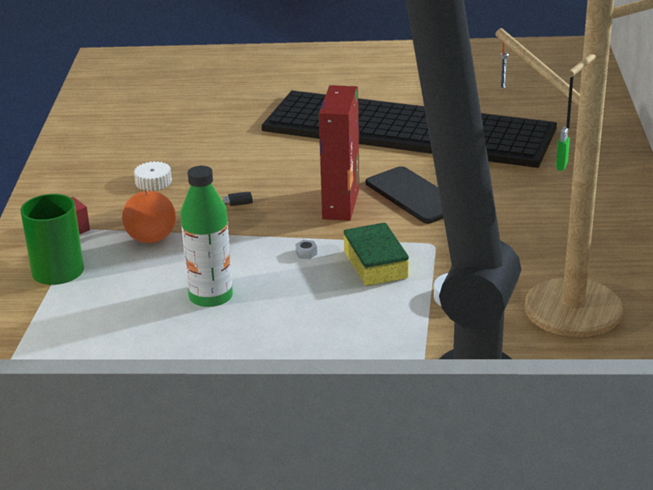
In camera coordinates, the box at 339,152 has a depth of 1.7 m.
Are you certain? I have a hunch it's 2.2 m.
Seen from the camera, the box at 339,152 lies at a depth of 1.7 m.
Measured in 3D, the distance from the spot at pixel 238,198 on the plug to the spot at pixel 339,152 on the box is 0.2 m.
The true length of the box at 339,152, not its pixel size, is 0.2 m.
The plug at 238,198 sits 1.8 m from the camera.
